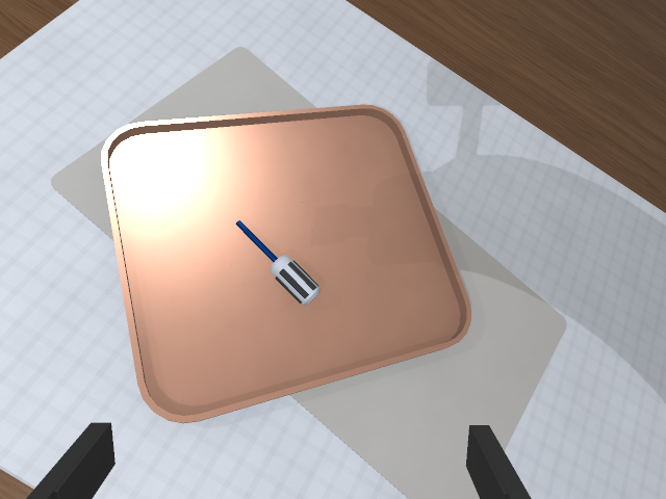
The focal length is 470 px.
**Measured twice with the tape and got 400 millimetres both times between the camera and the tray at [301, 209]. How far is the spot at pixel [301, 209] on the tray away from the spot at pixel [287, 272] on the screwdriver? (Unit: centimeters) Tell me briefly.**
6.8 cm

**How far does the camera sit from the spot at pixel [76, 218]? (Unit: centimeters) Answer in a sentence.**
That's 35.1 cm.

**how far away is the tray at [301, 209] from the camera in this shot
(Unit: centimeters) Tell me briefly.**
Using the given value, 40 cm.

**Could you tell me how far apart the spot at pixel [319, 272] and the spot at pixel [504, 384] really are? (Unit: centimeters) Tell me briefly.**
Straight line: 18.1 cm.

